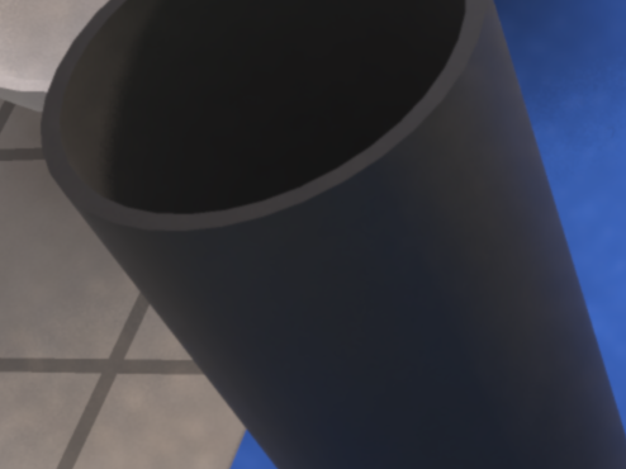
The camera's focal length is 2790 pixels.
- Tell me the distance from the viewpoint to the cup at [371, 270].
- 37.5cm.
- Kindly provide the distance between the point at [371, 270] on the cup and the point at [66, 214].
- 19.5cm.
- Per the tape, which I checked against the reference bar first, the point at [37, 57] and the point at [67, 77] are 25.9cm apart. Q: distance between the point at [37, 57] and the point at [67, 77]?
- 25.9cm.
